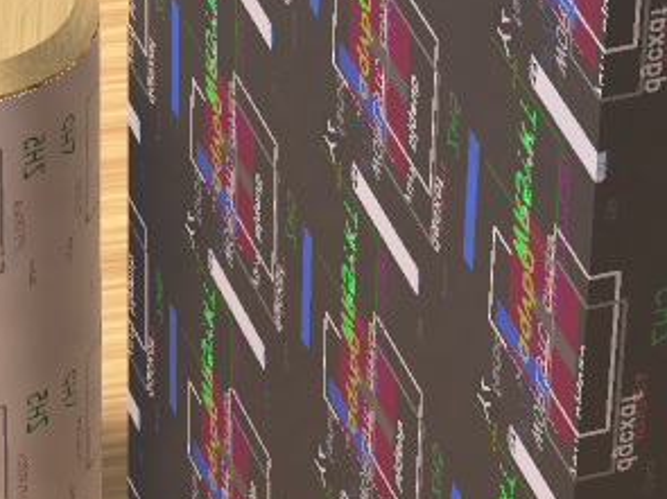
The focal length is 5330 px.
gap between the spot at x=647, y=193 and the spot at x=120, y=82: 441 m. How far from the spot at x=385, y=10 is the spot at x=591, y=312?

75 mm

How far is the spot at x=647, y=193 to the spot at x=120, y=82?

About 441 mm, going by the photo. Is 441 m a typo?

